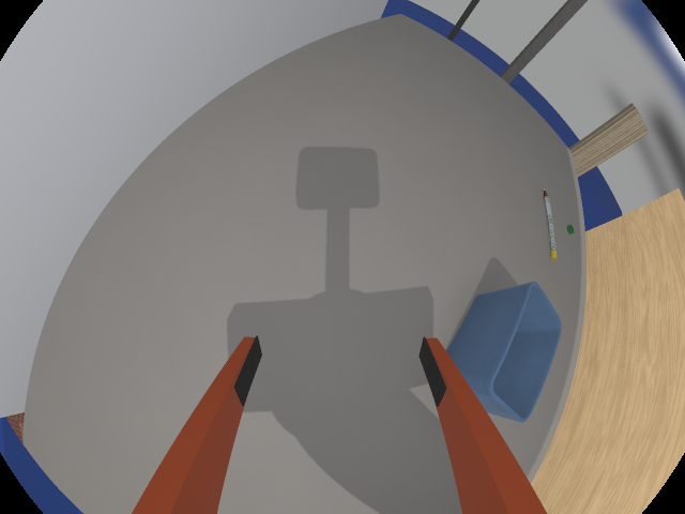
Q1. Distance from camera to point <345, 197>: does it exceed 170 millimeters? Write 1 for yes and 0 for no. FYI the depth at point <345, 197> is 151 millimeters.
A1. 0

